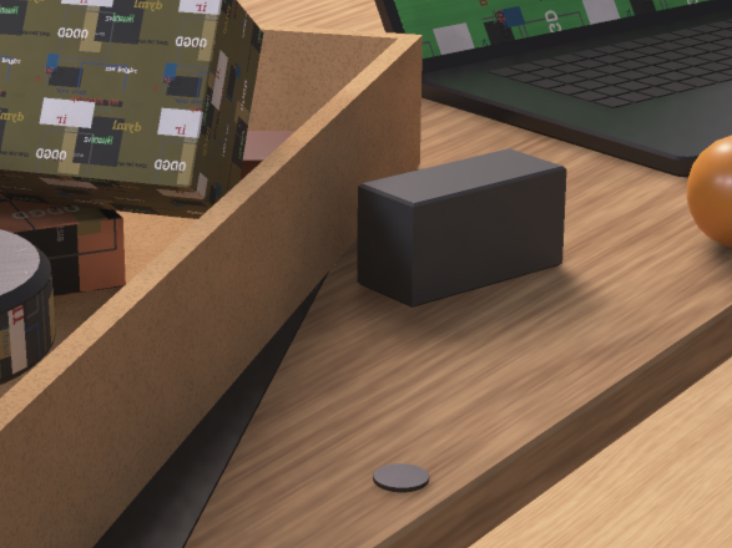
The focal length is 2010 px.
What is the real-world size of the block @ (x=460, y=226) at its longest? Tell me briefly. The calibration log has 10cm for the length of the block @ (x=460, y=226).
It's 10cm long.
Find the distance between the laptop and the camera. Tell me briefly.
132.8cm from the camera.
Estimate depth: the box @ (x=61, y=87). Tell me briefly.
It's 85.6cm away.
